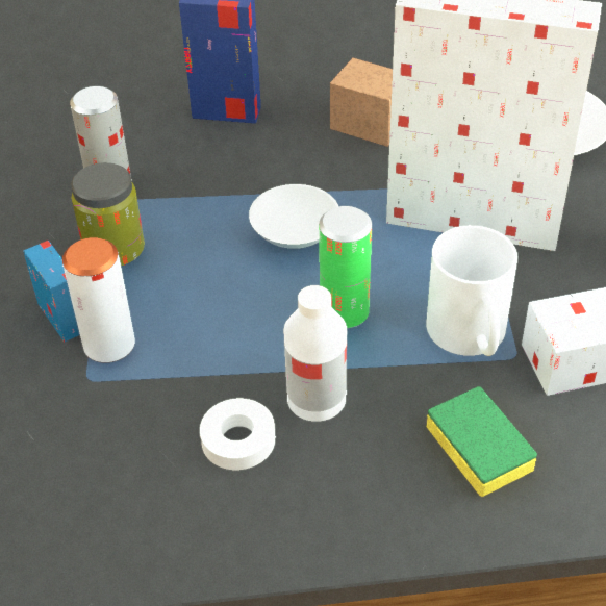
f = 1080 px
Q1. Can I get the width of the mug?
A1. 0.08 metres.

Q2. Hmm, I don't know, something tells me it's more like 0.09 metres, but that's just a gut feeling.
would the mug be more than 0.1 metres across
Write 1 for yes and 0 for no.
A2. 0

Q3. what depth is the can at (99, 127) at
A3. 1.22 metres.

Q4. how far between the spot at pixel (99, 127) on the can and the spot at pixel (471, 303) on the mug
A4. 0.47 metres.

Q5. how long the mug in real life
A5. 0.13 metres.

